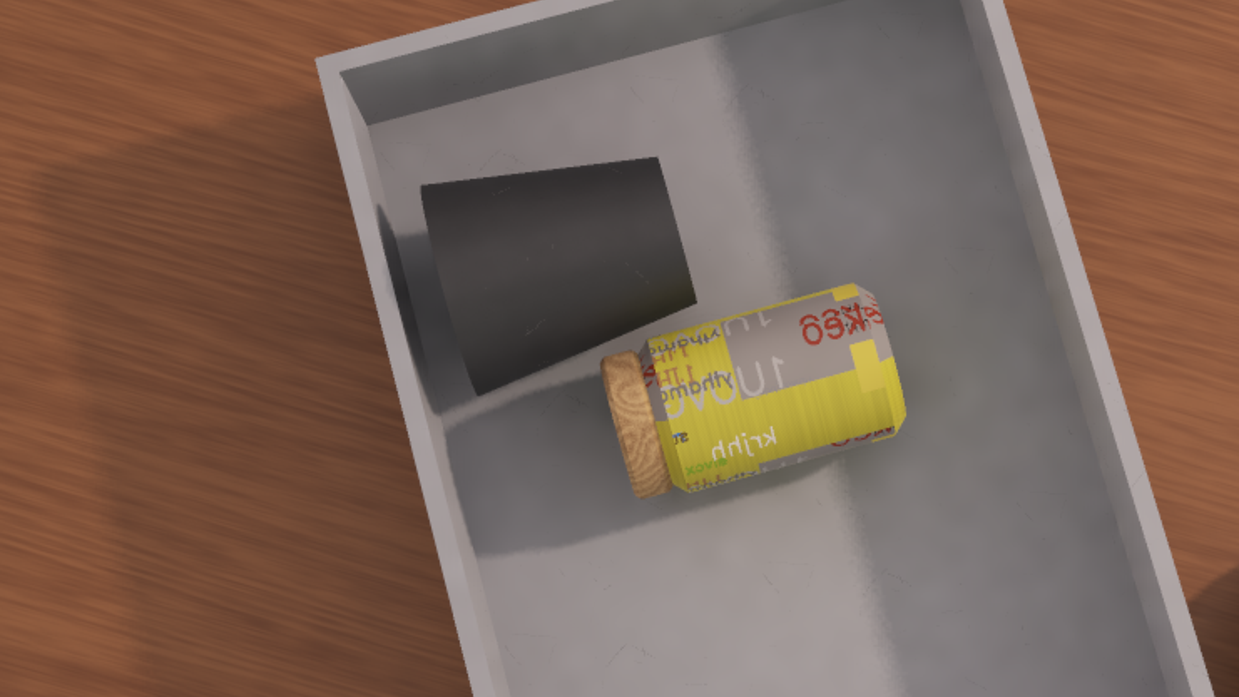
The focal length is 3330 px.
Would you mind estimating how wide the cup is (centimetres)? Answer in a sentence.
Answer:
I'd put it at 9 cm.
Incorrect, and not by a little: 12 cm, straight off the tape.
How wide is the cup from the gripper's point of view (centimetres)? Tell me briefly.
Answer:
12 cm wide.
